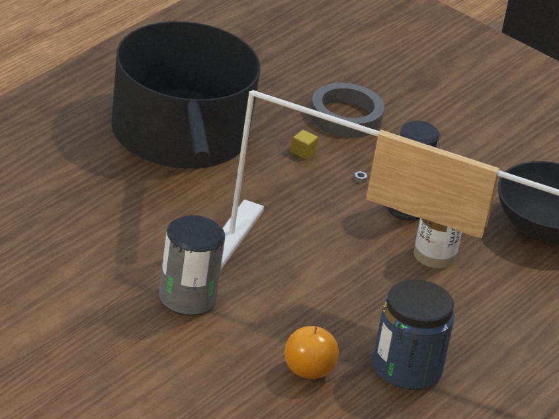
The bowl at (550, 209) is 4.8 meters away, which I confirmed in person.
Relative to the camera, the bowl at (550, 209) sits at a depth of 4.8 meters.
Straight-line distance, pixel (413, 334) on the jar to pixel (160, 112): 0.76 meters.
